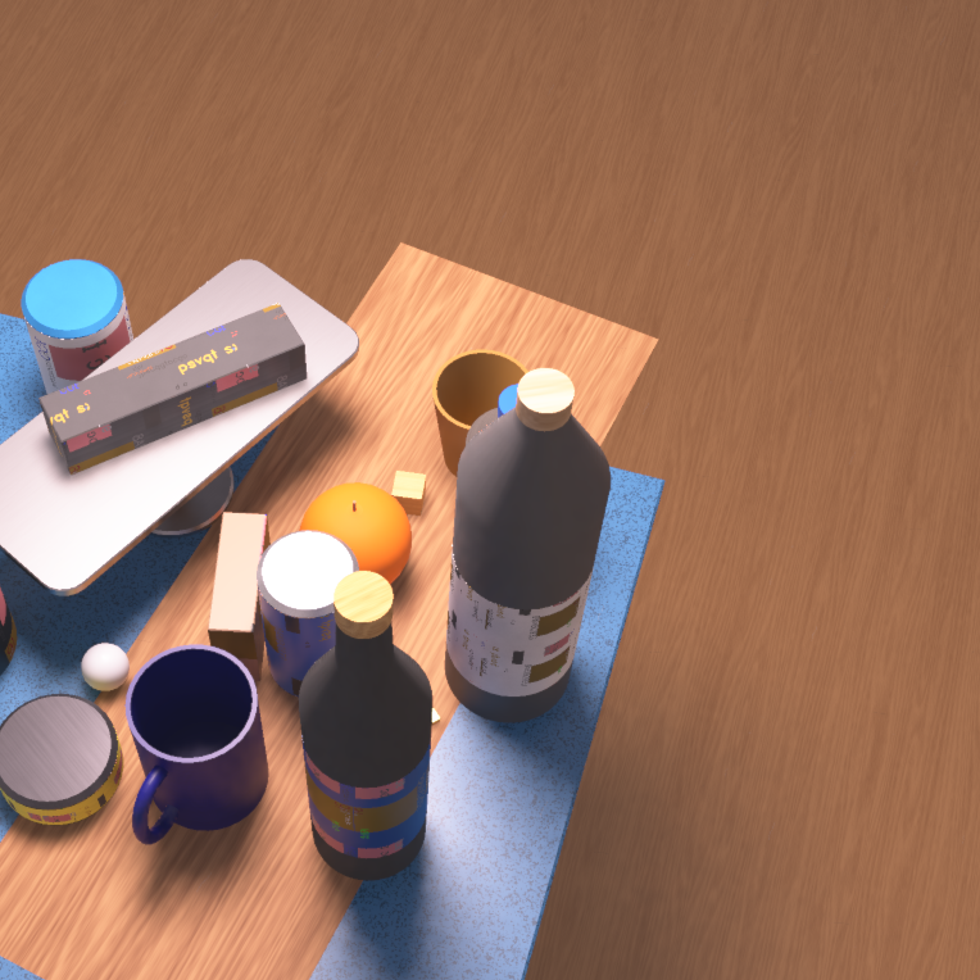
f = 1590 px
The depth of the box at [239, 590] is 106.9 cm.
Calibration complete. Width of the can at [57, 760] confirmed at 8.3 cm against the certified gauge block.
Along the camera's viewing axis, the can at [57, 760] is 105 cm out.
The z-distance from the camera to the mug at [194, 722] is 109.3 cm.
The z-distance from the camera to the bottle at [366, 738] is 86.8 cm.
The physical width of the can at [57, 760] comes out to 8.3 cm.
